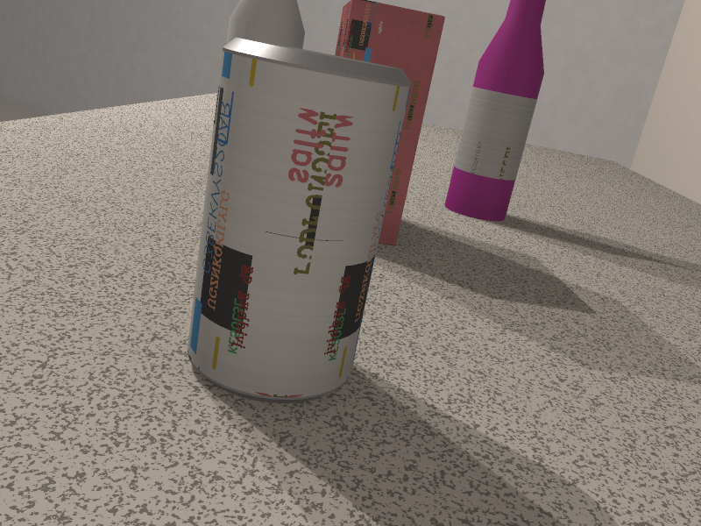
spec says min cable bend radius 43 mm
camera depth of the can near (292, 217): 206 mm
